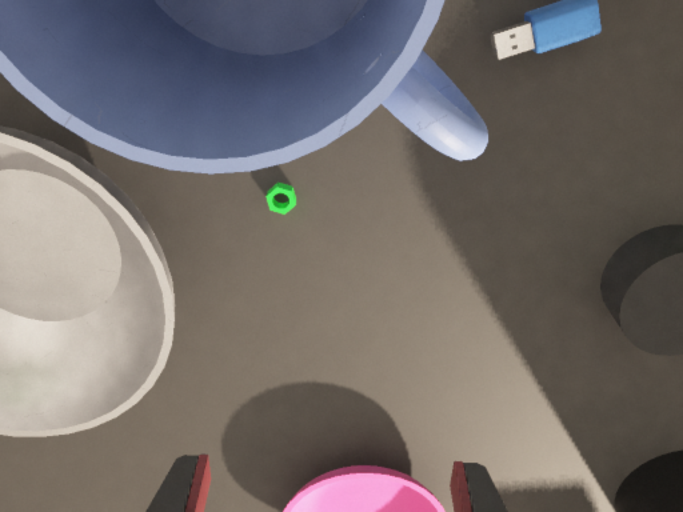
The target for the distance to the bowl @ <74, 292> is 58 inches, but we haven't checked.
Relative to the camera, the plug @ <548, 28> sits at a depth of 8 inches.
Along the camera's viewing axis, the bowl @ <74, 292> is 10 inches out.
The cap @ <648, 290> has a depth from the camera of 9 inches.
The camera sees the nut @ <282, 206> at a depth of 9 inches.
